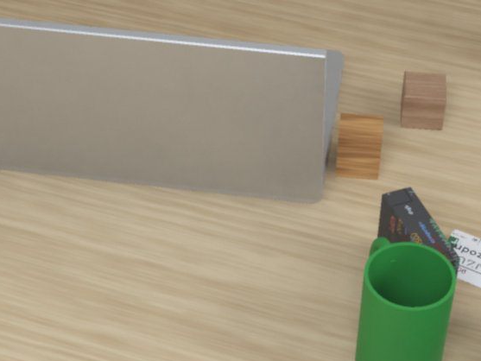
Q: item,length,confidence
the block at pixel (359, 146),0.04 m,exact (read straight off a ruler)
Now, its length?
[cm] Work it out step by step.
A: Real span ≈ 4.0 cm (your figure)
So the length is 4.0 cm.
